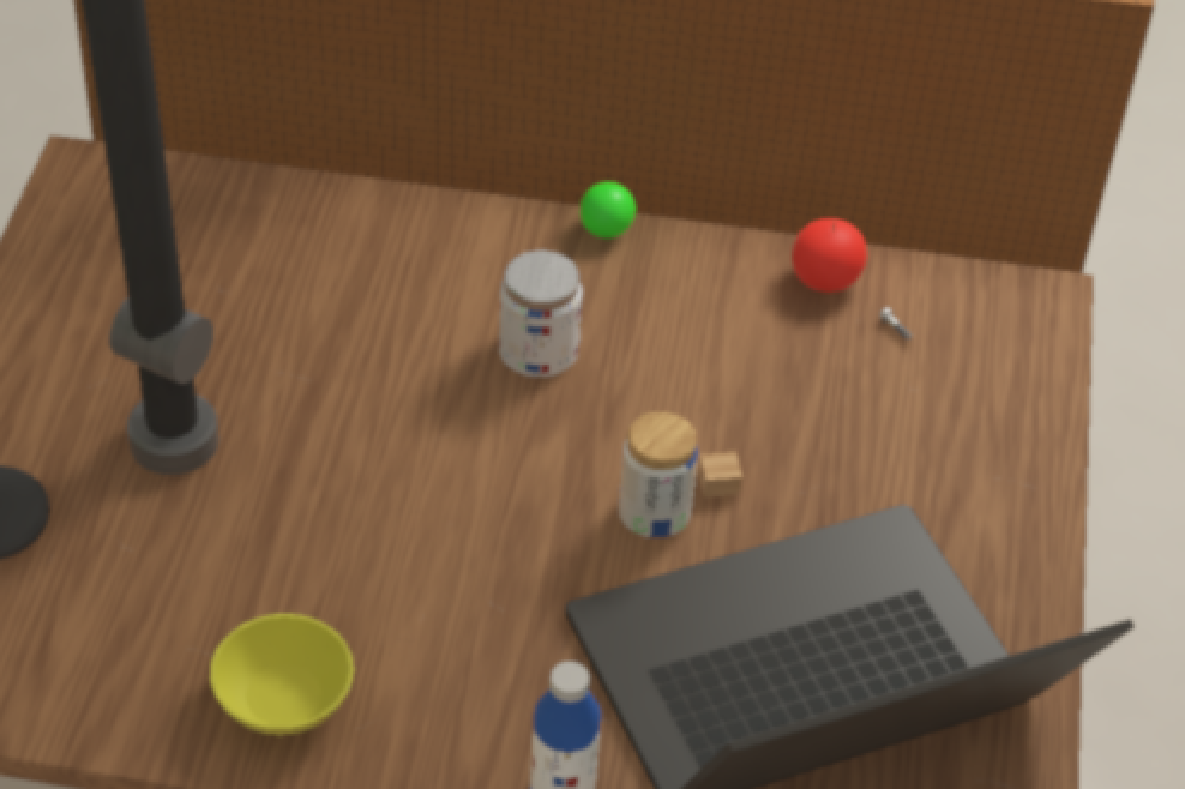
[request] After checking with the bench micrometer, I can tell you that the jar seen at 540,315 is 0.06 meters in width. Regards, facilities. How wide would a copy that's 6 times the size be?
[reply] That comes to 0.36 meters.
